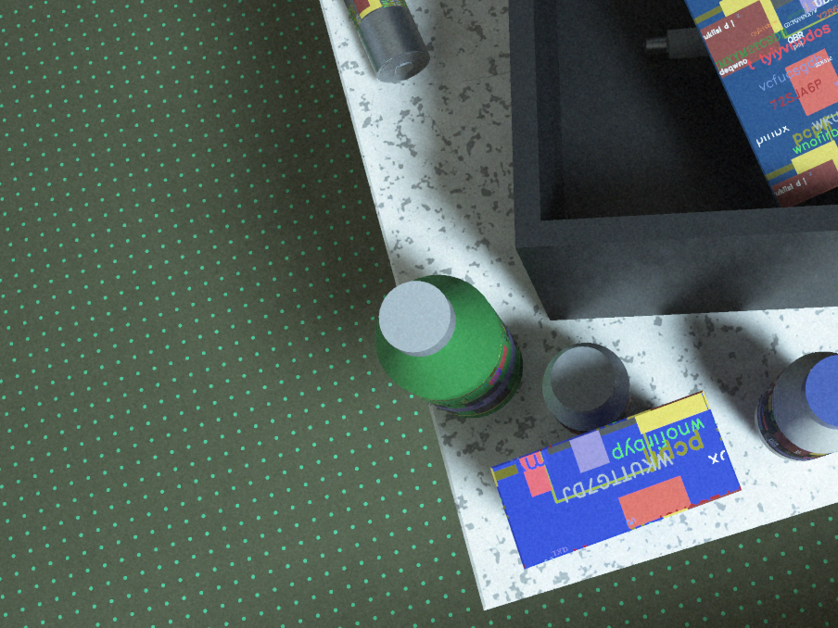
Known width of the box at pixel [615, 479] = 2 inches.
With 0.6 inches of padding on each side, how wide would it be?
3.2 inches.

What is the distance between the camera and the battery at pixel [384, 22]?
Roughly 31.3 inches.

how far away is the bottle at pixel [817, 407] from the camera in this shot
Roughly 22.8 inches.

